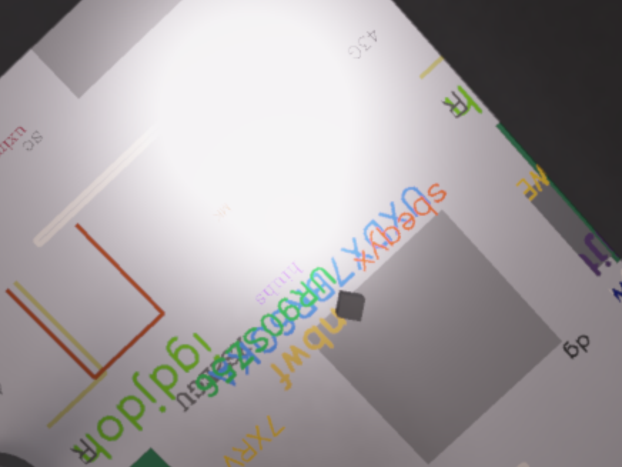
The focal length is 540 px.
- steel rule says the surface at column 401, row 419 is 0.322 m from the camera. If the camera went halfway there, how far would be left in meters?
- 0.161 m
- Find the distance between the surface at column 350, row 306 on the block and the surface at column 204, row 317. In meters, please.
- ~0.083 m
